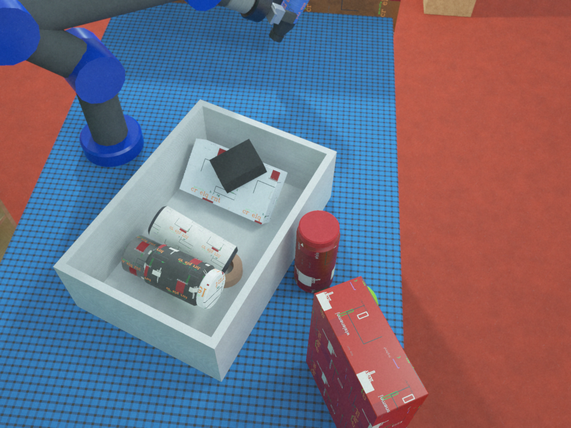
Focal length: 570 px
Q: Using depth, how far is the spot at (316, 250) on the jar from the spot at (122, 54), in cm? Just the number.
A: 71.6
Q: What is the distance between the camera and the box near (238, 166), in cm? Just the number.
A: 91
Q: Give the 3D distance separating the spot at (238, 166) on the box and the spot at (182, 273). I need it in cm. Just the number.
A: 21.6
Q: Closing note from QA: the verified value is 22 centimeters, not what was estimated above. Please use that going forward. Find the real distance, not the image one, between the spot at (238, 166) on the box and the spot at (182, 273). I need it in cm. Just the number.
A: 22
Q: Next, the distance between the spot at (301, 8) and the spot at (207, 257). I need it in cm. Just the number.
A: 57.1
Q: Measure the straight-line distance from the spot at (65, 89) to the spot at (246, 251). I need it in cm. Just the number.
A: 173.9
